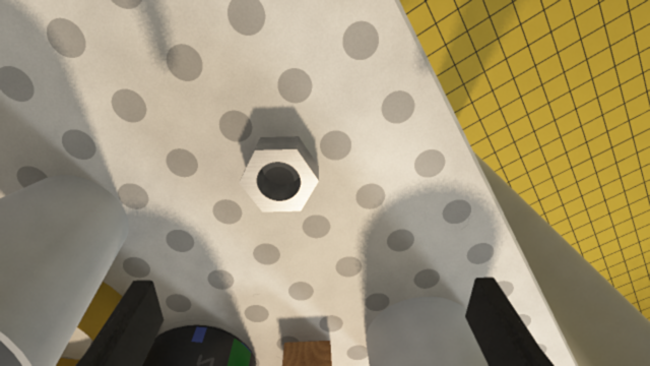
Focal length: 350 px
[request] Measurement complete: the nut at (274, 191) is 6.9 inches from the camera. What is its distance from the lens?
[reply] 6.9 inches
